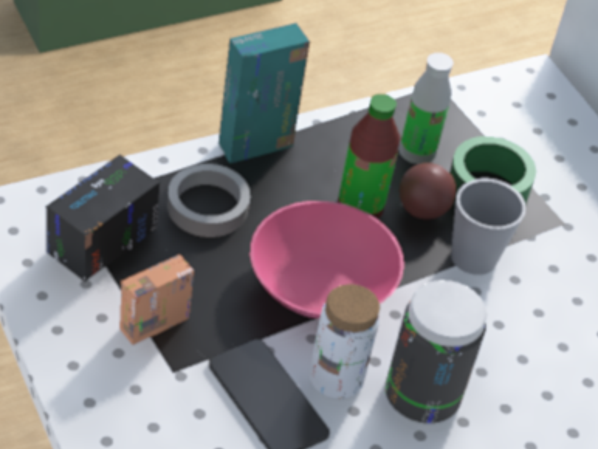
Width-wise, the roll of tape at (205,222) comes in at 0.1 meters.
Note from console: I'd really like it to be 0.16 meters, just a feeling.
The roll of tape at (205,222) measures 0.1 meters across.
